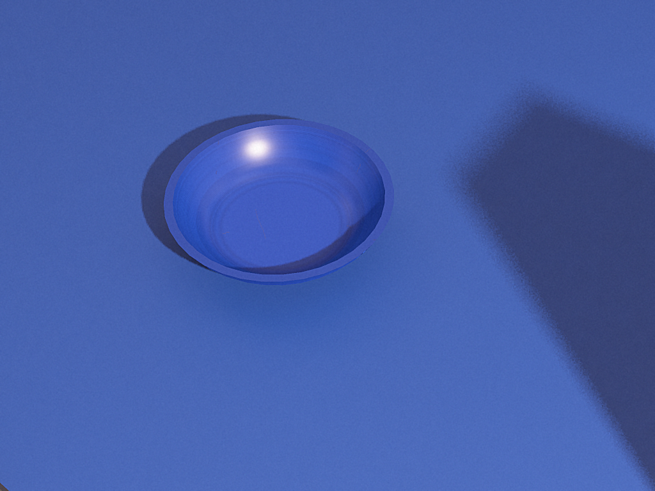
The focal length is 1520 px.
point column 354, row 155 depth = 0.52m.
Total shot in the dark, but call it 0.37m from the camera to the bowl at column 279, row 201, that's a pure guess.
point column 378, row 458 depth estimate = 0.45m.
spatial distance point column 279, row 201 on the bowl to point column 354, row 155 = 0.03m.
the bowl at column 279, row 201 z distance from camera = 0.52m.
